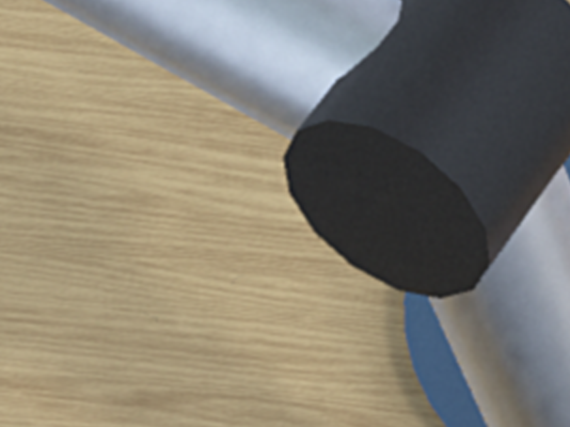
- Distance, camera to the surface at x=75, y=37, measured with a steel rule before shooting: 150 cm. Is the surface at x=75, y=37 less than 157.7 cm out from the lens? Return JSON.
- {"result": true}
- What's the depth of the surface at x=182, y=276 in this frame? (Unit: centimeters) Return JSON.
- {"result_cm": 142.7}
